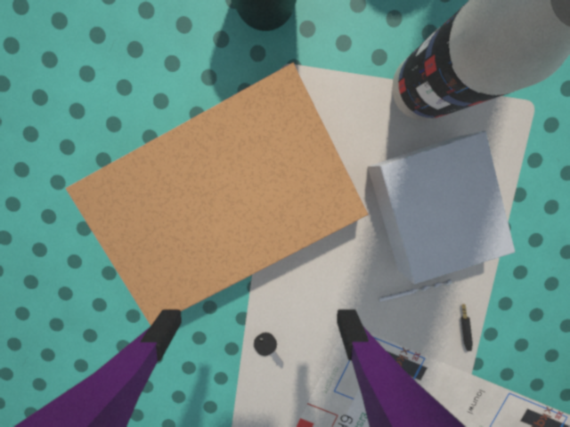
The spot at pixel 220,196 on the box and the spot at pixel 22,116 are 19.6 cm apart.
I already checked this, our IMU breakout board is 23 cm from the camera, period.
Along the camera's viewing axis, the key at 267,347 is 30.4 cm out.
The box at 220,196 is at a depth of 25.3 cm.
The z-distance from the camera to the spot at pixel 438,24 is 27.1 cm.
